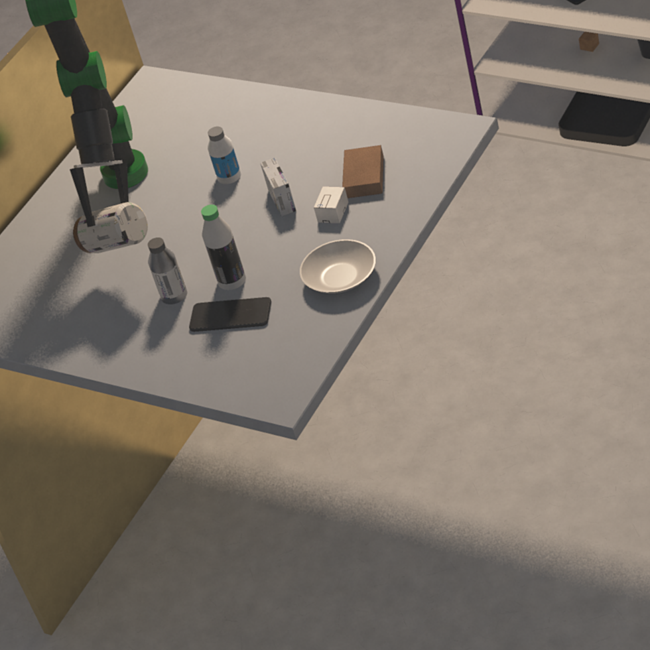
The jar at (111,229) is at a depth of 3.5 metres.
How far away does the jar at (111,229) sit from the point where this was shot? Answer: 3.5 metres
